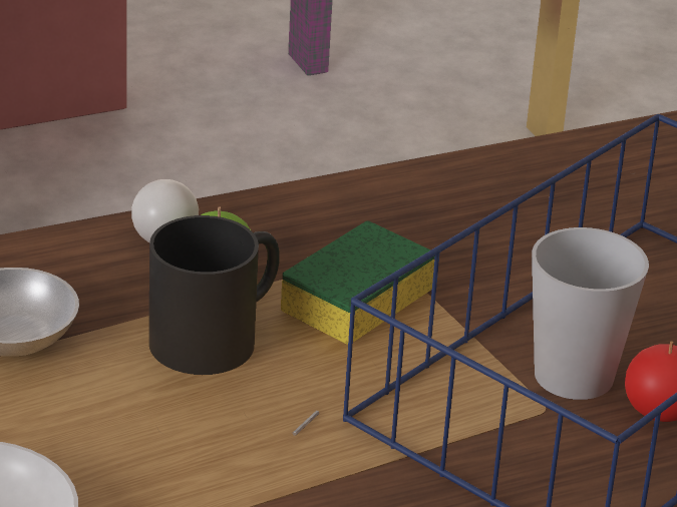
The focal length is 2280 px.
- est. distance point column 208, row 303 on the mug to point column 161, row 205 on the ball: 18cm
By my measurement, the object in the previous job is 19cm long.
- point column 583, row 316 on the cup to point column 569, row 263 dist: 8cm
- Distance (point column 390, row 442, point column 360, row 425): 3cm
